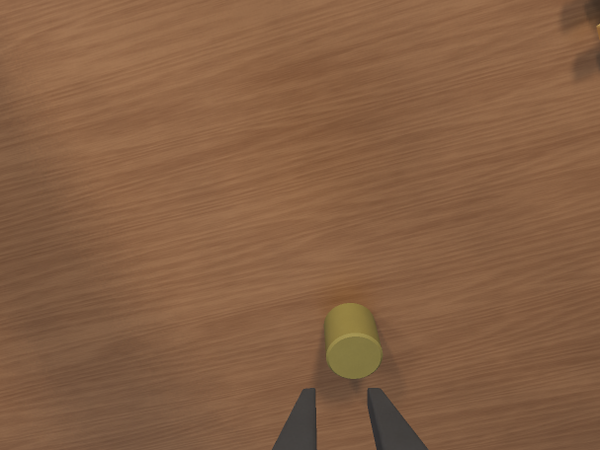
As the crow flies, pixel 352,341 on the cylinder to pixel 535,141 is 128 millimetres.
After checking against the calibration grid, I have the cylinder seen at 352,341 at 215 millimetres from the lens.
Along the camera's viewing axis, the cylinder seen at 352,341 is 215 millimetres out.
